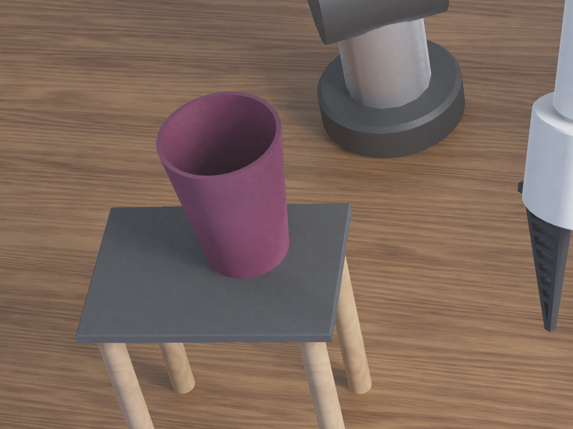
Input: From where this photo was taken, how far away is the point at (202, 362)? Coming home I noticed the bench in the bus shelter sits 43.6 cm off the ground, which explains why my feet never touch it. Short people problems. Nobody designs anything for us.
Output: 135.9 cm
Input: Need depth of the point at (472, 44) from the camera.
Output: 155.9 cm
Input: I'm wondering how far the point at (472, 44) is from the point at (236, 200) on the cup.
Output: 50.7 cm
